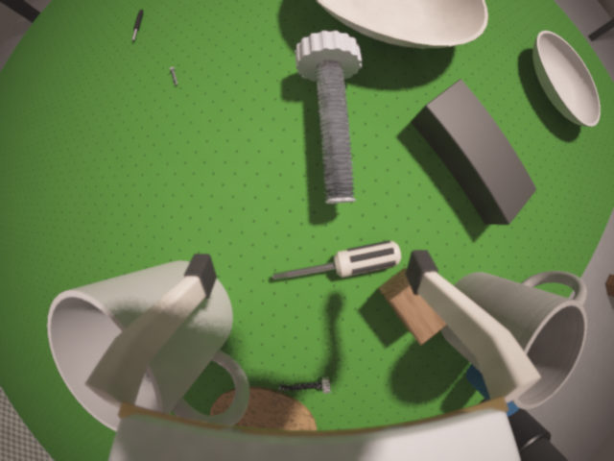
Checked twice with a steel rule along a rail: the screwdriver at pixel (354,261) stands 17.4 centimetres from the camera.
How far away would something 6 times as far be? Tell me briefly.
It works out to 104.4 centimetres.
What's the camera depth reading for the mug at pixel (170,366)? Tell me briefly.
The distance between the lens and the mug at pixel (170,366) is 10 centimetres.
